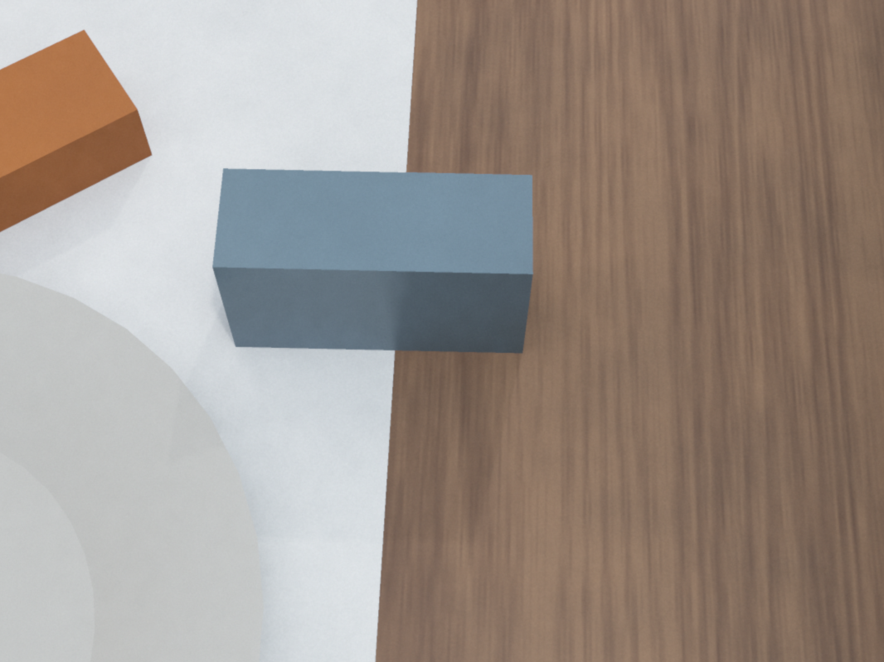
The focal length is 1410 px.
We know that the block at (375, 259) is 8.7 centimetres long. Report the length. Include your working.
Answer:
Physical size = 8.7 cm (from the question)
Answer: 8.7 cm
